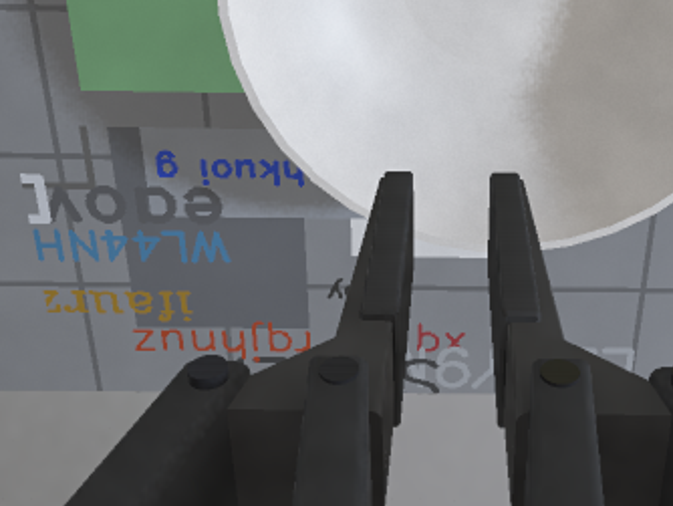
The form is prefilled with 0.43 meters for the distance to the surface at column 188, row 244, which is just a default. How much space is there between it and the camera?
0.358 meters
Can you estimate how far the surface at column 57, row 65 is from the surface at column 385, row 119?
0.121 meters
